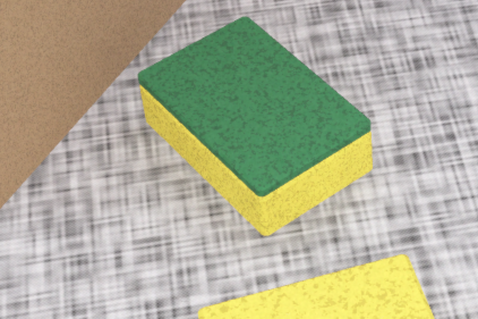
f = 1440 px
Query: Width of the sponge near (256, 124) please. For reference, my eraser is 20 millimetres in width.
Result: Just about 69 millimetres.
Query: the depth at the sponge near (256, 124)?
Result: I'd say 641 millimetres.
